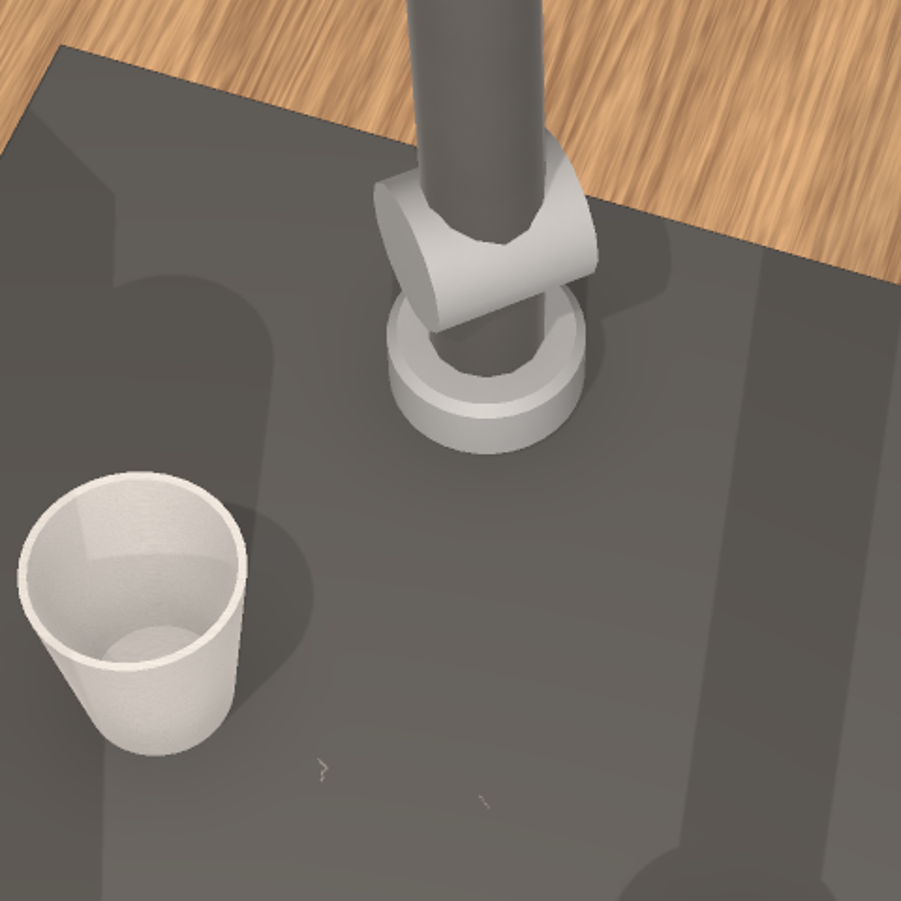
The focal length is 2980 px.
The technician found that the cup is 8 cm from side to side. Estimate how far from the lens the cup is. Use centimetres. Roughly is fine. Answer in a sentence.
The distance from the camera to the cup is 117 cm.
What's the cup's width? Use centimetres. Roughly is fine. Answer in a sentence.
The width of the cup is 8 cm.
